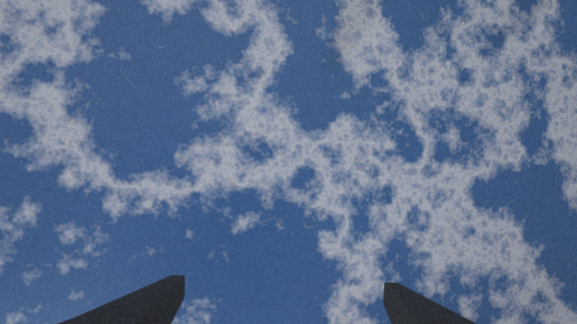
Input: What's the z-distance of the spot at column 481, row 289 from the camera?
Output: 25.2 centimeters
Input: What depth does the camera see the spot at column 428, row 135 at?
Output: 24.7 centimeters
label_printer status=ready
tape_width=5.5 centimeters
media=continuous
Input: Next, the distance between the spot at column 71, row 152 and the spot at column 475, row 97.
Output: 24.1 centimeters
